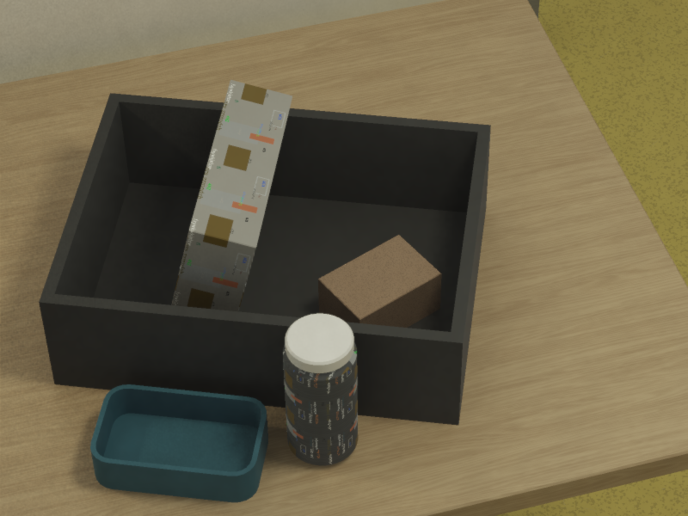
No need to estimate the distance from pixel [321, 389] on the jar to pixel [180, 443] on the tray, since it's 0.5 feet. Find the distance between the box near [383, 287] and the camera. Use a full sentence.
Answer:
The z-distance from the camera to the box near [383, 287] is 5.2 feet.
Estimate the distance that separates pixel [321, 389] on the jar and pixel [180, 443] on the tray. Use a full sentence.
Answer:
A string stretched from pixel [321, 389] on the jar to pixel [180, 443] on the tray would measure 0.5 feet.
